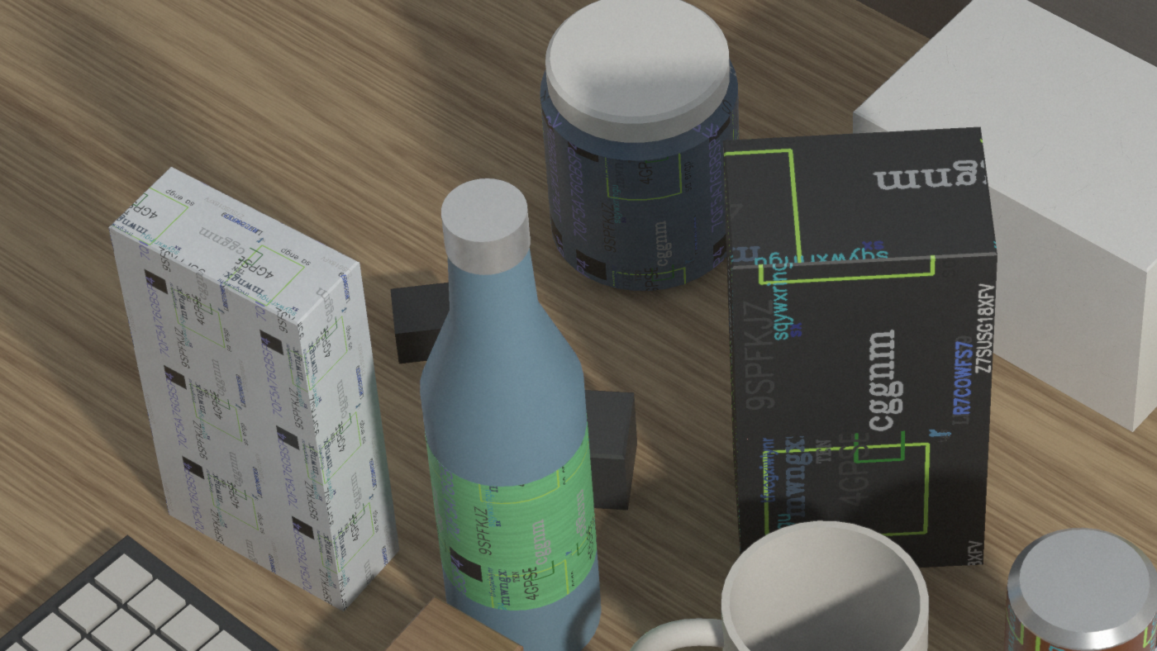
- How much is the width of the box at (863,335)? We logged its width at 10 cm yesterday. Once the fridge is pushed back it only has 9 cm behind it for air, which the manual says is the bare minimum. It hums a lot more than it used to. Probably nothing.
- For the box at (863,335), the width is 10 cm.
